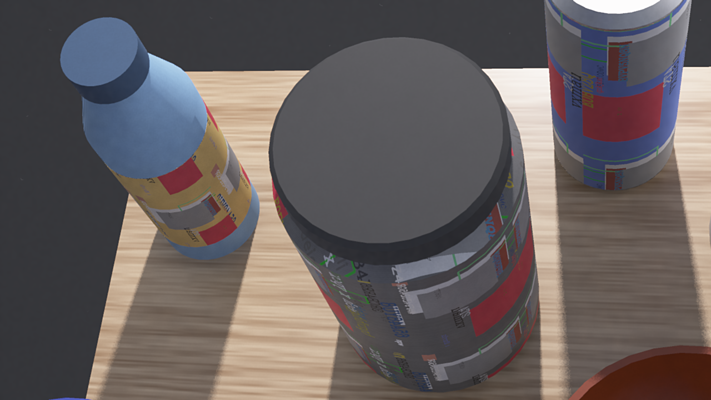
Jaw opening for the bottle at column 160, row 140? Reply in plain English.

Probably around 47 mm.

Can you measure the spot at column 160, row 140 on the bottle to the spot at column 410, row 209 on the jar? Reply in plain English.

That's roughly 129 mm.

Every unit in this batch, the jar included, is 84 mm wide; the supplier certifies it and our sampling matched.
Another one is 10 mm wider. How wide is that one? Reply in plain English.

It works out to 94 mm.

